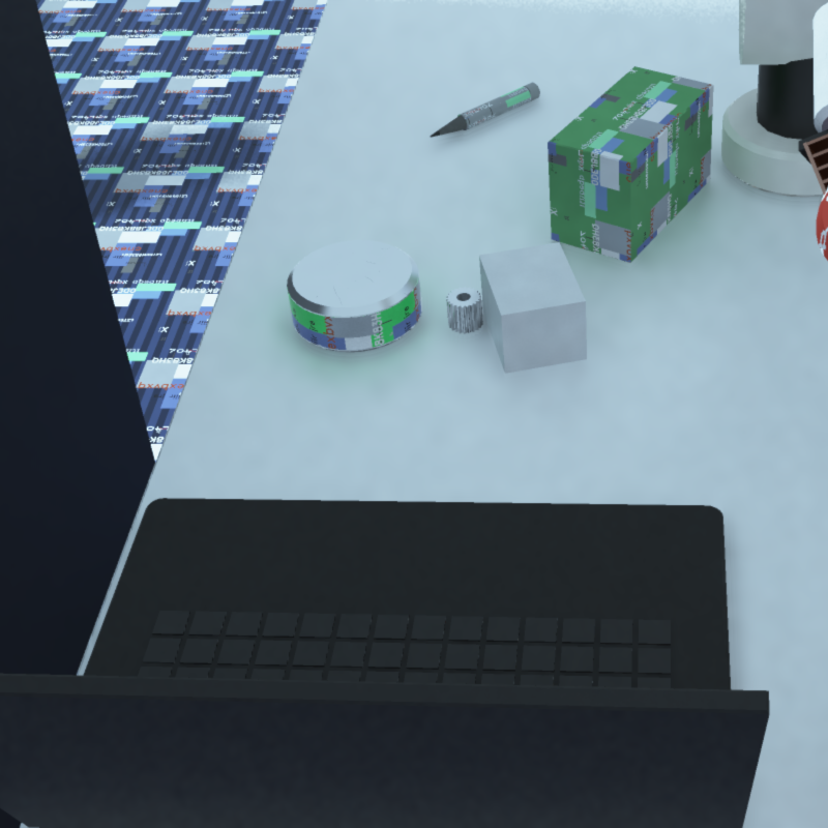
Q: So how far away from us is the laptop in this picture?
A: 789 mm
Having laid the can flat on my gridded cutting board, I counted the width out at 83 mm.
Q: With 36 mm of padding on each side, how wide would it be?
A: 155 mm
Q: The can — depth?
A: 979 mm
